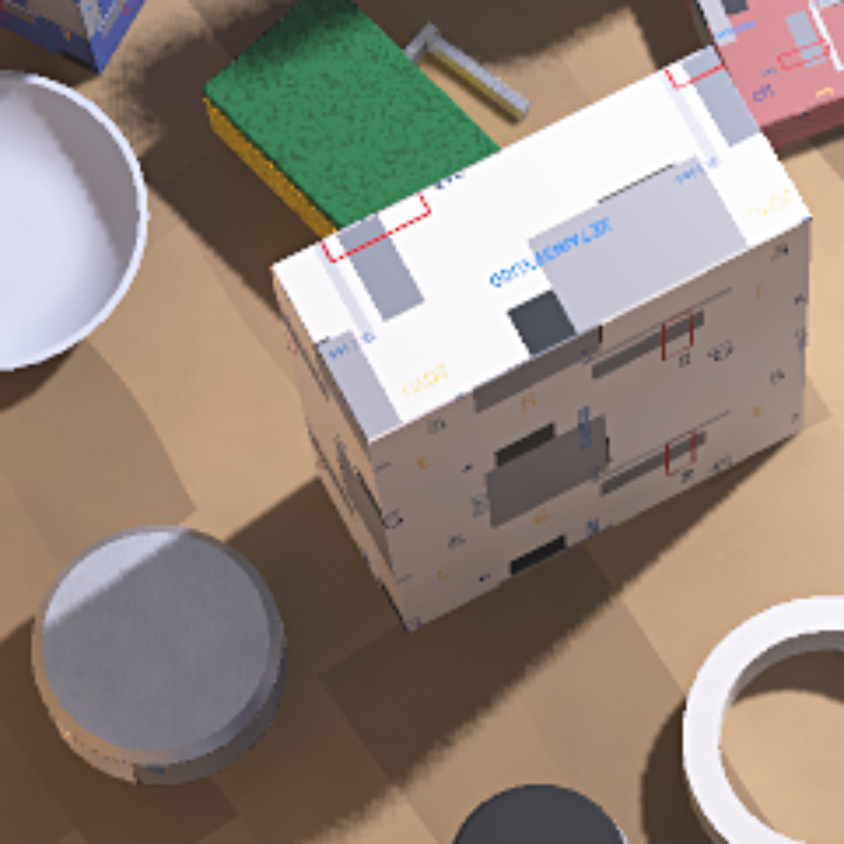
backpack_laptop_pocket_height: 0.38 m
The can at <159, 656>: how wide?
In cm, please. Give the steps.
Distance from the camera ≈ 184.4 cm
Opposite edges: (33, 654), (285, 654)
Apparent size = 285 - 33 = 252 px
Focal length ≈ 5450 px
Real size = distance from the camera · apparent size / focal length = 184.4 · 252 / 5450 = 8.5 cm
